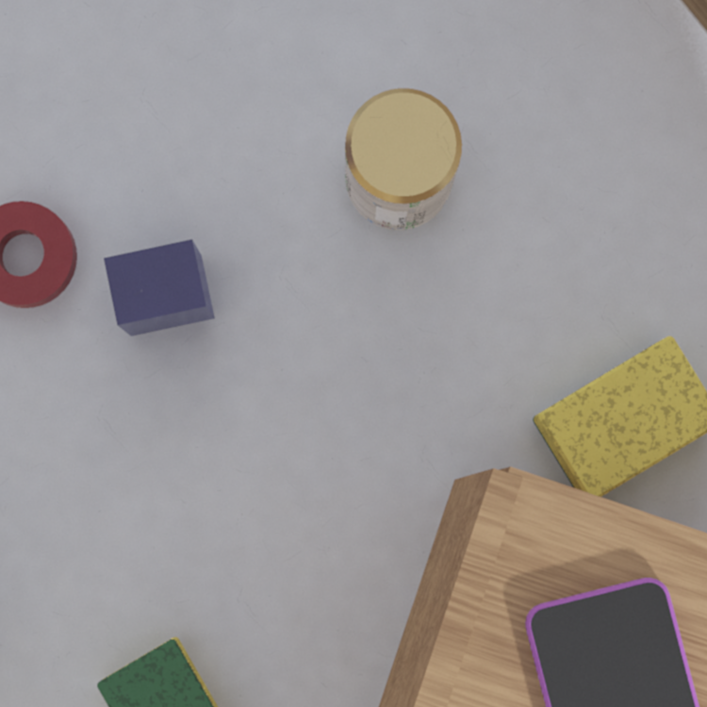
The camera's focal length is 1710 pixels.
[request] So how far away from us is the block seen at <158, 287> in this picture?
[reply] Approx. 110.9 cm
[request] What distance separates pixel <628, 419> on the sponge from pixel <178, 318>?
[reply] Approx. 30.5 cm
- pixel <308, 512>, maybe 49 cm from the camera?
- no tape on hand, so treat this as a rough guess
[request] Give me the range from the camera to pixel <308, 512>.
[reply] Approx. 116.7 cm
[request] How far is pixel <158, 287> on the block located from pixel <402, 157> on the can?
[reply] Approx. 17.9 cm
